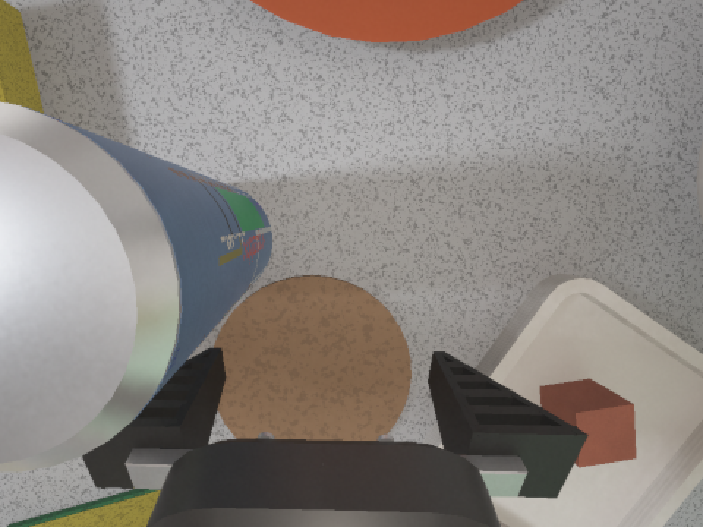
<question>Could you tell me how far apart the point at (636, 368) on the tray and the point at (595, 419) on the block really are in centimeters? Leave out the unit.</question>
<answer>5</answer>
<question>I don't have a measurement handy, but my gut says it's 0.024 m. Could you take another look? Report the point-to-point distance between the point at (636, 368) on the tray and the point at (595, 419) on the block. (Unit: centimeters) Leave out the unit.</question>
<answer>5</answer>
